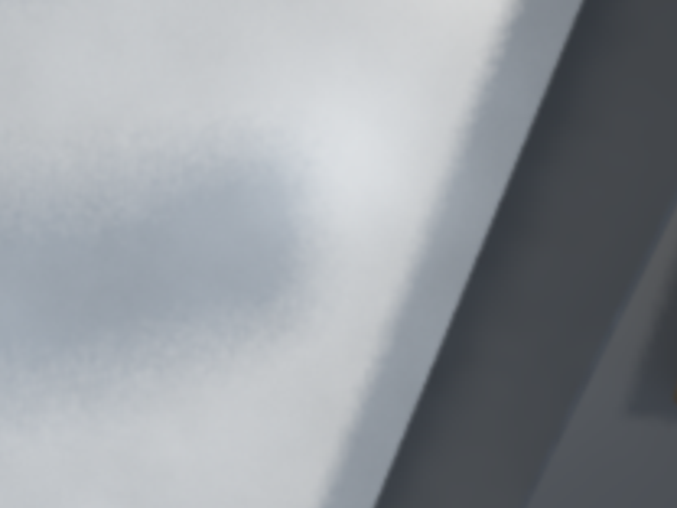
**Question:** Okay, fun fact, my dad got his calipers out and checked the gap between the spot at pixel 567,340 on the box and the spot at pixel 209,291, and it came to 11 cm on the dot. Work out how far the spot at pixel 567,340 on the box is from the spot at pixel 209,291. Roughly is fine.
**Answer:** 11 cm

